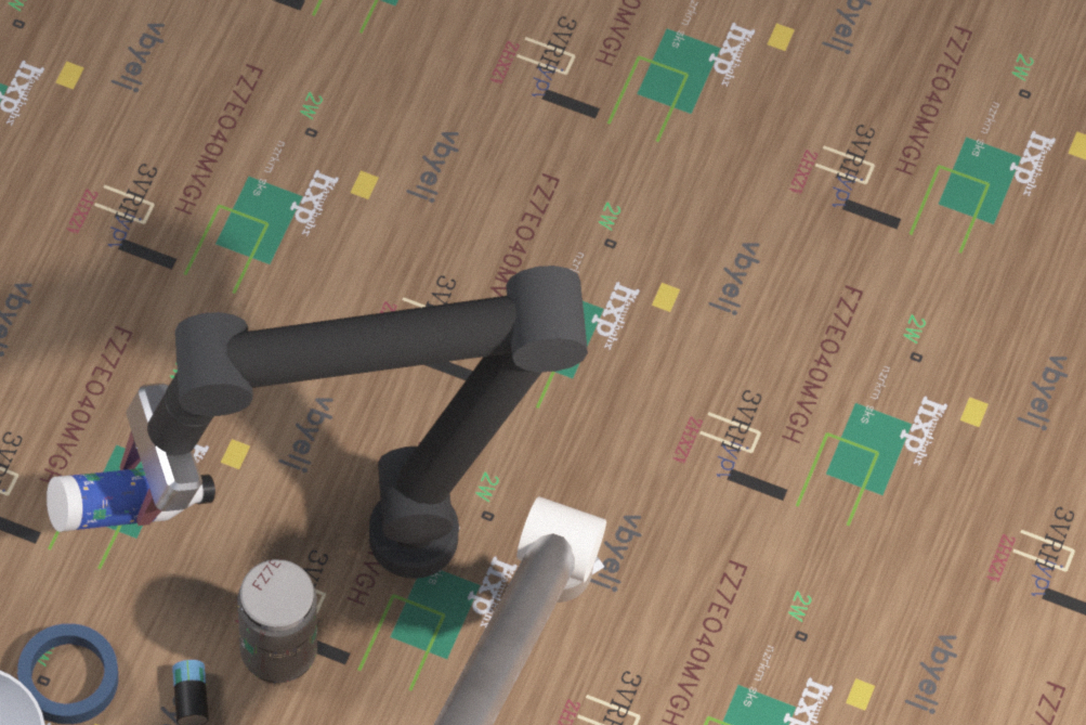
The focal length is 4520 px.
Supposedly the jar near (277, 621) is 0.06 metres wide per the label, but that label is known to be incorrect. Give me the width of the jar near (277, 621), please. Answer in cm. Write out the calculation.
Distance ~ 454.1 cm
Endpoints: (238, 620), (316, 620)
Span in pixels = 316 - 238 = 78 px
Real span = distance * span in pixels / focal length = 454.1 * 78 / 4520 = 7.8 cm
